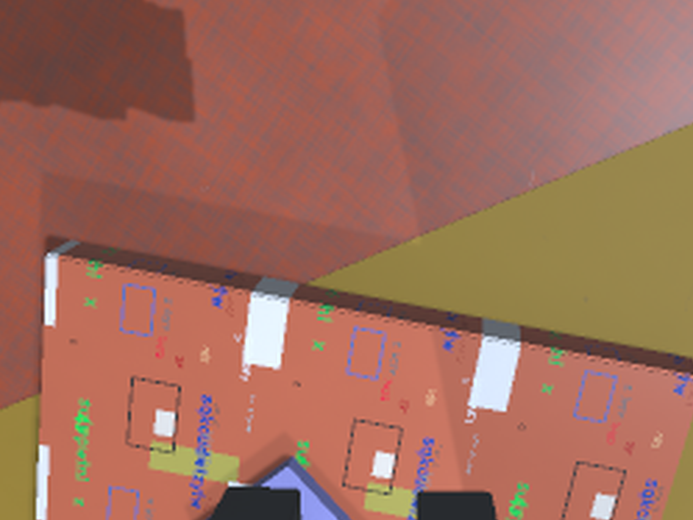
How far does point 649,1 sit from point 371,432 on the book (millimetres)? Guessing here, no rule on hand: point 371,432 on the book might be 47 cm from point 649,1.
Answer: That's roughly 182 millimeters.
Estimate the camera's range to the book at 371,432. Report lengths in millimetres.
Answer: The book at 371,432 sits about 338 millimeters away.
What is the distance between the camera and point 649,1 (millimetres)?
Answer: Estimated at 303 millimeters.
